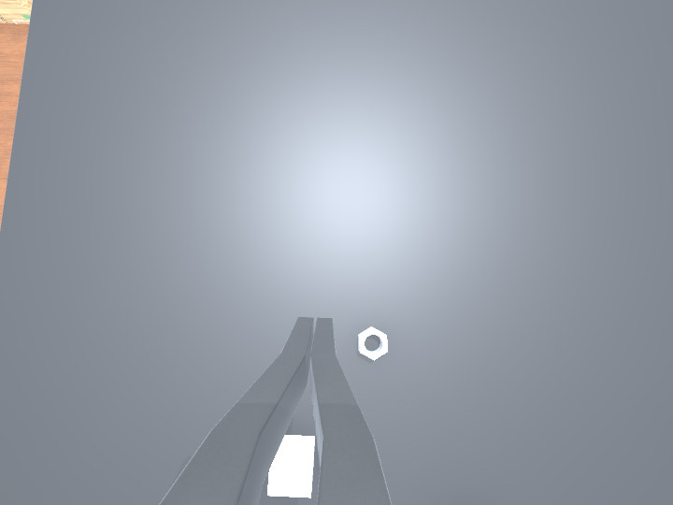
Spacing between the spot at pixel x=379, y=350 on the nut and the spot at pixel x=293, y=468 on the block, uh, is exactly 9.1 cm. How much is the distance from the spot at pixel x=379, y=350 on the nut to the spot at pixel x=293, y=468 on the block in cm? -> 9.1
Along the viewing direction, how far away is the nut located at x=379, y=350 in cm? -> 25.6
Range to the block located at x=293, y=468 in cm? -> 22.9
